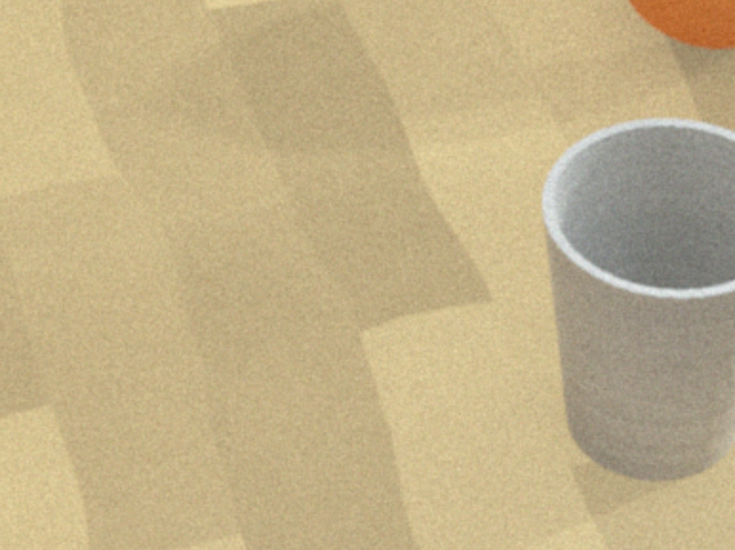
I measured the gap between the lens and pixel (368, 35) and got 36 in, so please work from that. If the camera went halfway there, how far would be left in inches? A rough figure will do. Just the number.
18
